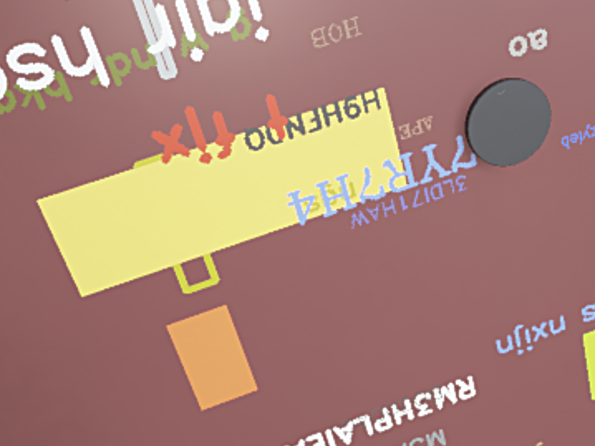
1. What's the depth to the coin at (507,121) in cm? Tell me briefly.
The z-distance from the camera to the coin at (507,121) is 16.6 centimeters.
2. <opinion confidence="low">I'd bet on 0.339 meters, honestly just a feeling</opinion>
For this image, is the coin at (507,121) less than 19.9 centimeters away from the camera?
yes
